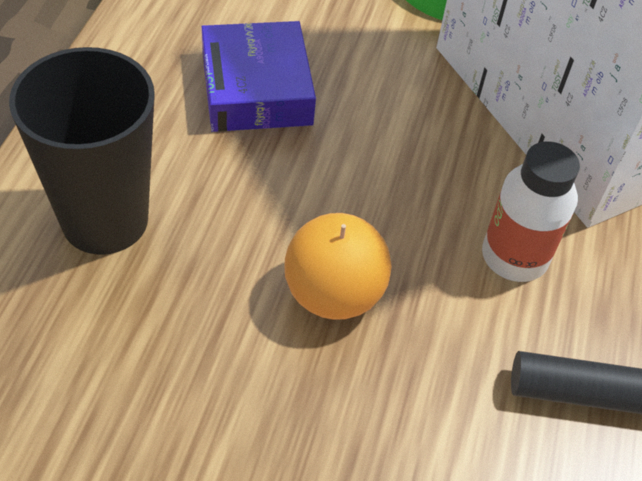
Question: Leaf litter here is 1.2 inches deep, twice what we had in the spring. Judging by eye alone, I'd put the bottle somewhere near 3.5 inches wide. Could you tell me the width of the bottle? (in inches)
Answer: Around 1.6 inches.

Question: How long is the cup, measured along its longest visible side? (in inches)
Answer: Around 4.7 inches.

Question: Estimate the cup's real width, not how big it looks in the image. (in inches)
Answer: Around 2.7 inches.

